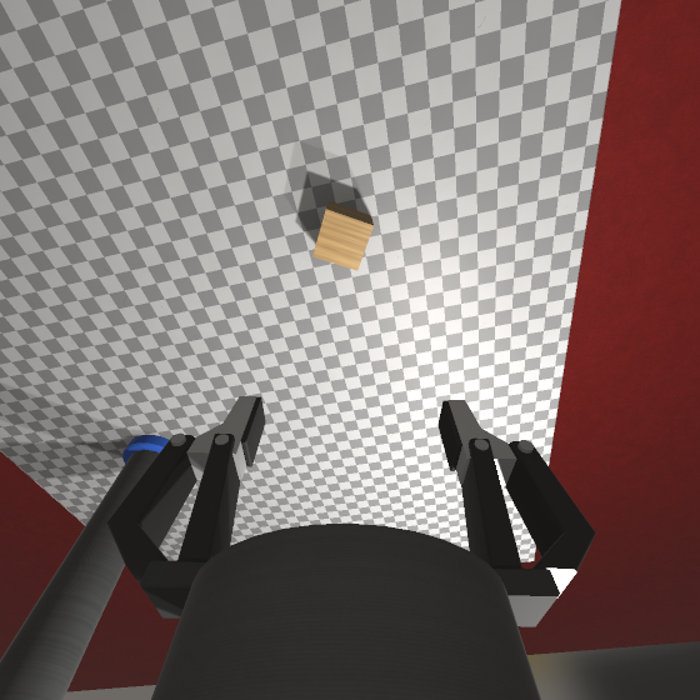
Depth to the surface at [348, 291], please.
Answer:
420 mm
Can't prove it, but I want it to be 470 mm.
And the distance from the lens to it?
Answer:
420 mm
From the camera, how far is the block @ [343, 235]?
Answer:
341 mm
